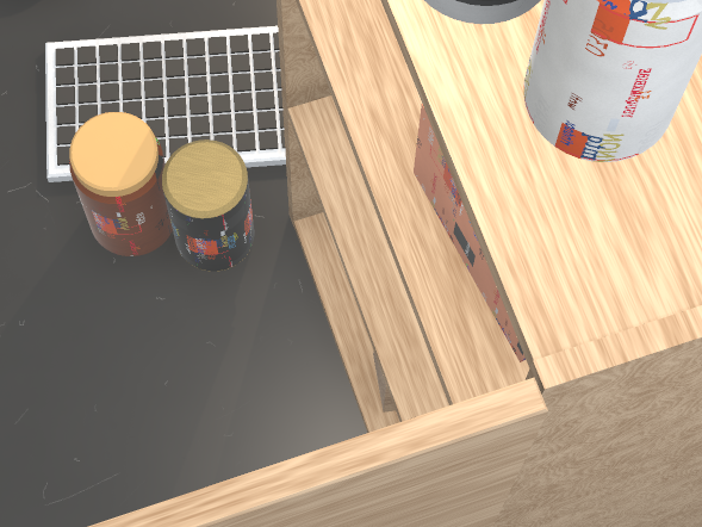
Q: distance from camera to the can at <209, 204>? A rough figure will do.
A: 117 cm
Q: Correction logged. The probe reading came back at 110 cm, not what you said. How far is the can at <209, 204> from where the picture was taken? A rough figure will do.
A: 110 cm
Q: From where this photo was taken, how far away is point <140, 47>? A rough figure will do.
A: 126 cm
